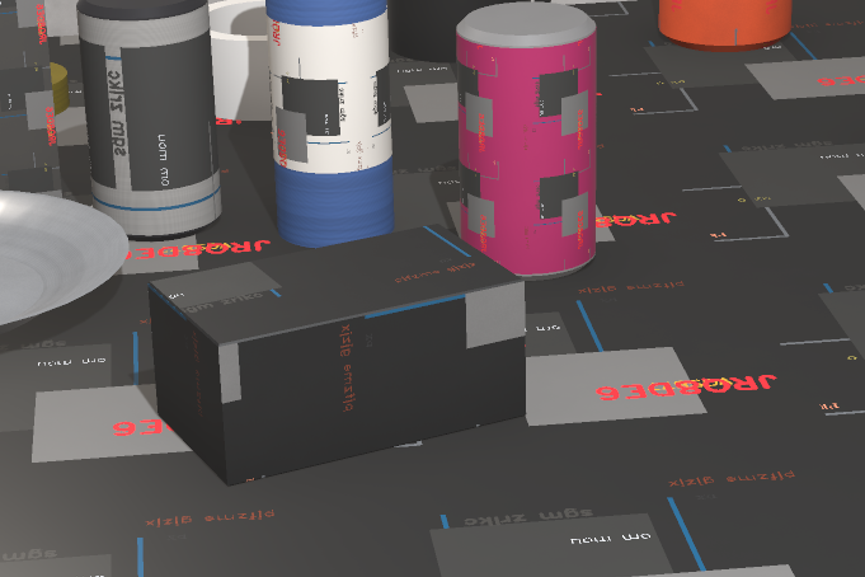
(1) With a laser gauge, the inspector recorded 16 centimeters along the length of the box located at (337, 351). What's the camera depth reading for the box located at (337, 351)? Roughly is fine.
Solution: 100 centimeters from the camera.
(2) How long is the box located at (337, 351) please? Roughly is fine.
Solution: 16 centimeters.
